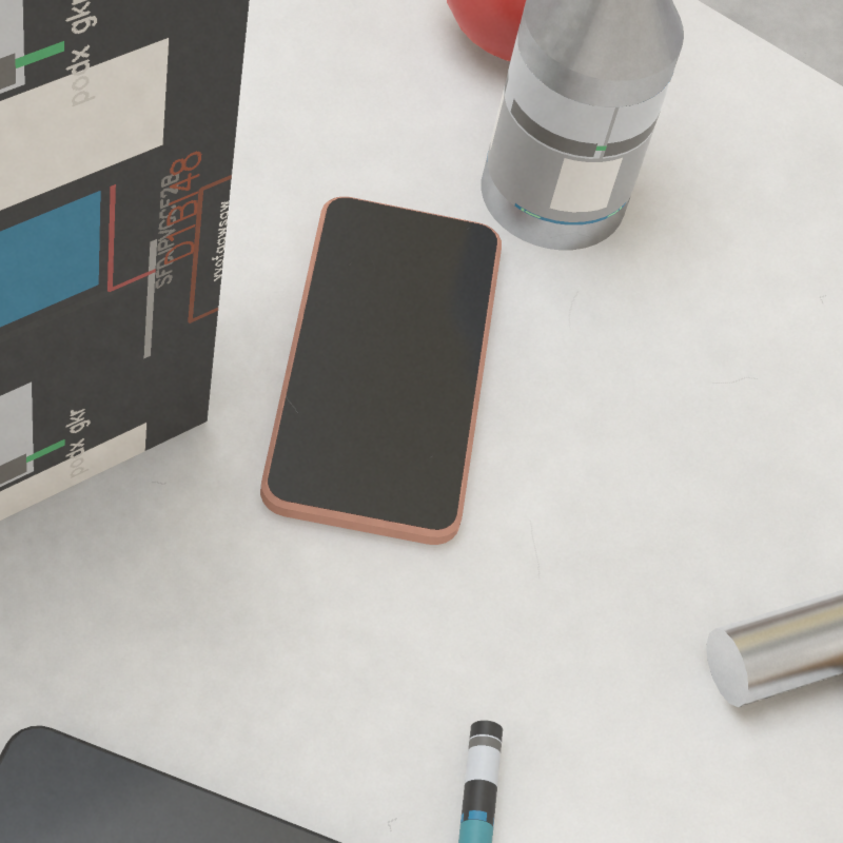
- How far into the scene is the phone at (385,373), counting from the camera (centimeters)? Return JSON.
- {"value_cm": 71.7}
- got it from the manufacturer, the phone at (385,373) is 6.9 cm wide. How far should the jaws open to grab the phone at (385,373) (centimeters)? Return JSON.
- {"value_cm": 6.9}
